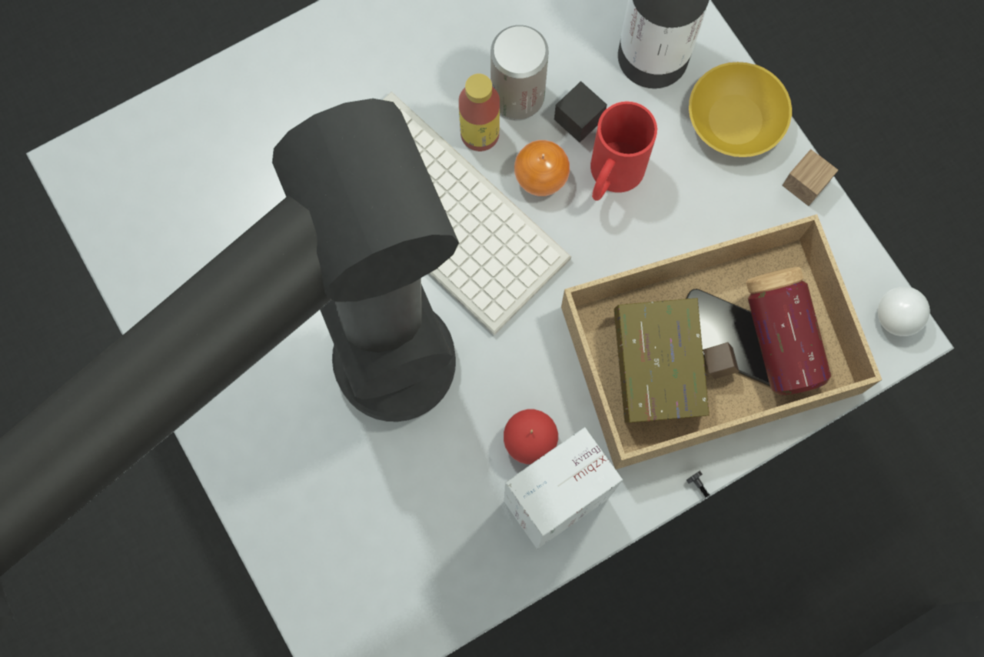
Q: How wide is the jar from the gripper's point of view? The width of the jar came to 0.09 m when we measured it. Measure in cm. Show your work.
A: Actual size ≈ 9.0 cm (as stated)
Answer: 9.0 cm
